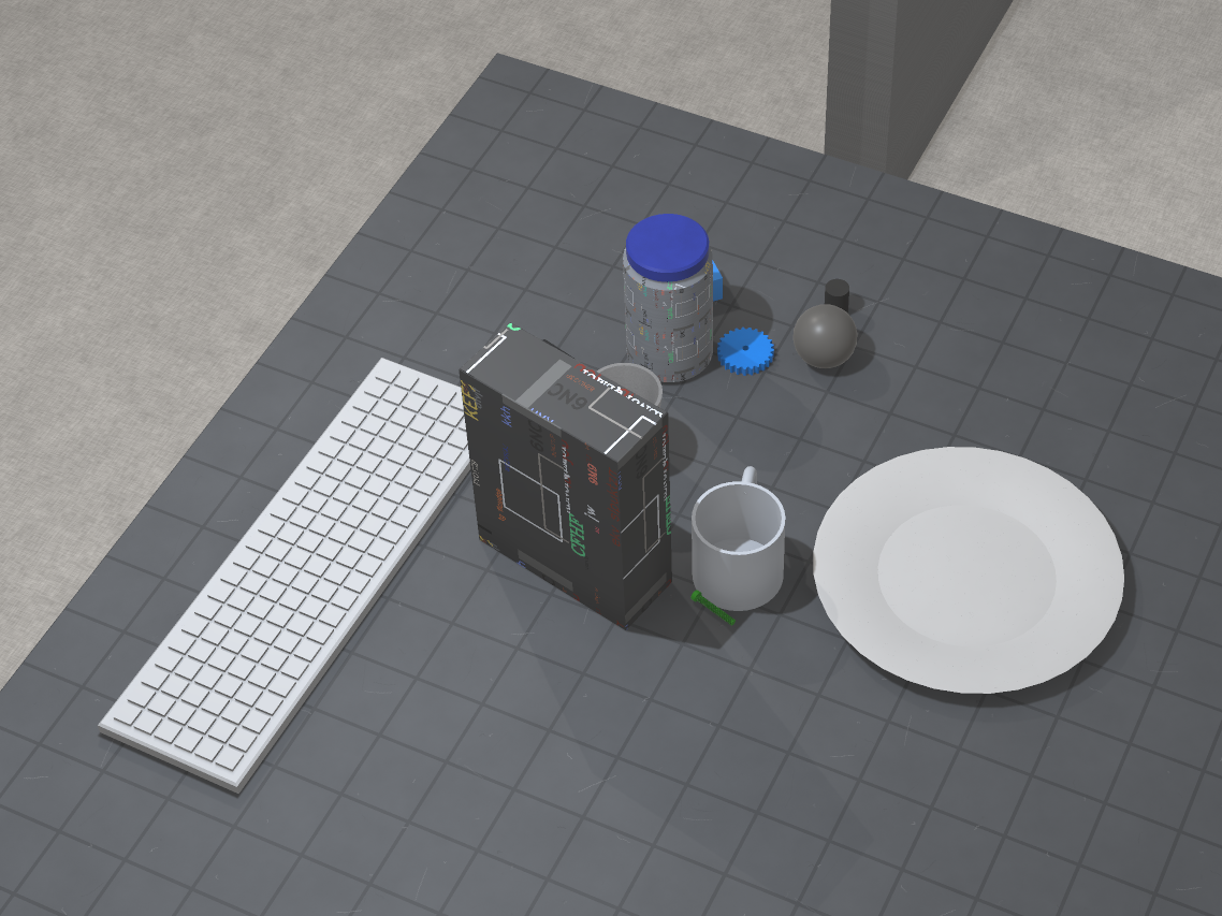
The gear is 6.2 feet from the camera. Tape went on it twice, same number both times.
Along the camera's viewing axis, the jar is 5.9 feet out.
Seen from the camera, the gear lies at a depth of 6.2 feet.
